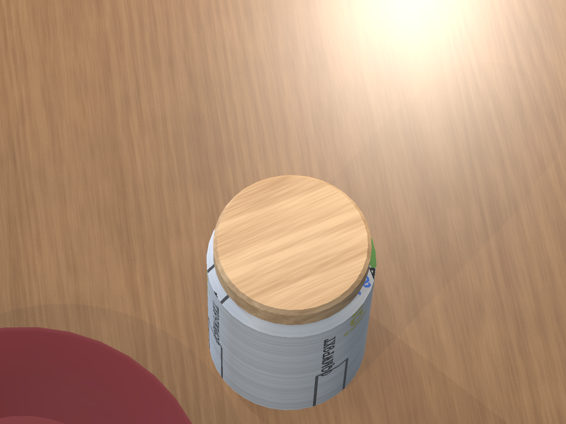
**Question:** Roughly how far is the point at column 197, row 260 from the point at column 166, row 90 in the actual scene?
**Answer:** Around 115 mm

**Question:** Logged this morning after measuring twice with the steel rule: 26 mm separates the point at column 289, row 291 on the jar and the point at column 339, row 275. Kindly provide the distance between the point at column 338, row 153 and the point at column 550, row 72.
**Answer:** Around 137 mm

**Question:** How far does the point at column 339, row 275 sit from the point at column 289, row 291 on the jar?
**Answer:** 26 mm

